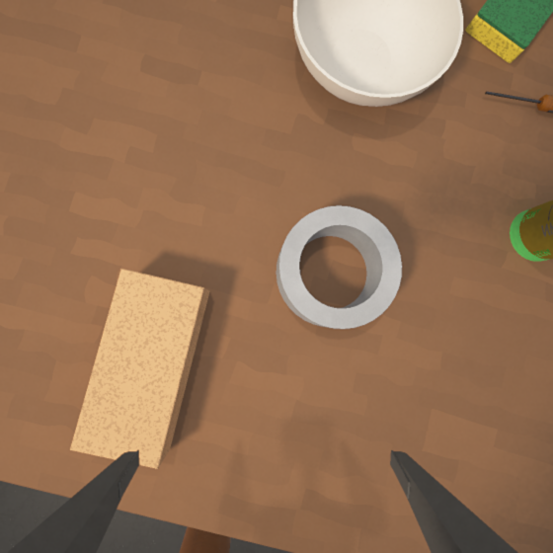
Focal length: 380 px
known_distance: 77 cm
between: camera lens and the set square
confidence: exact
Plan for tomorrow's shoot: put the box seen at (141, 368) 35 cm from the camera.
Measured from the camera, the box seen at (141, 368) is 32 cm away.
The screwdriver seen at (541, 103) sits 41 cm from the camera.
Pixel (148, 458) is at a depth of 31 cm.
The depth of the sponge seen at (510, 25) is 40 cm.
